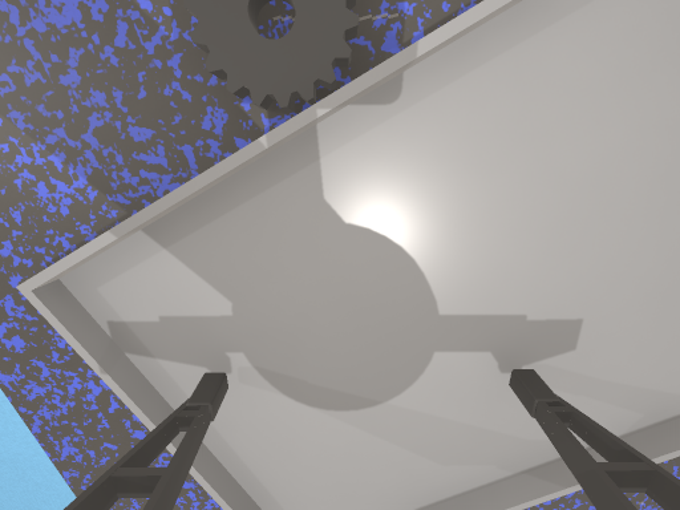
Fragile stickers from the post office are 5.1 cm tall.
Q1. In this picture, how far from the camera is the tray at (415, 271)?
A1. 10.8 cm

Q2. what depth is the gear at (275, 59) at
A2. 8.3 cm

